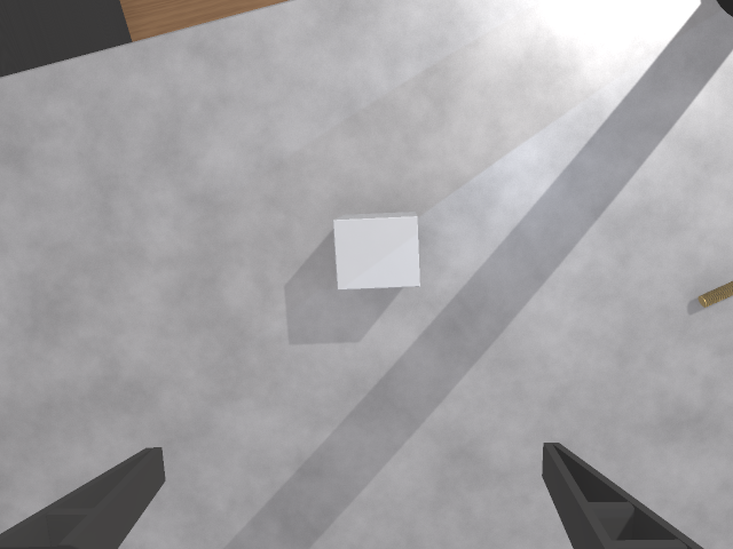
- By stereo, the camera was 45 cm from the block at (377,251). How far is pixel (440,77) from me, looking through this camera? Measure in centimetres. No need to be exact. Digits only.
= 51
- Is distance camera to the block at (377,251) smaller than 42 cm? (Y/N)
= N.
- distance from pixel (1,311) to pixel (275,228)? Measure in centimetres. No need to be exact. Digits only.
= 31
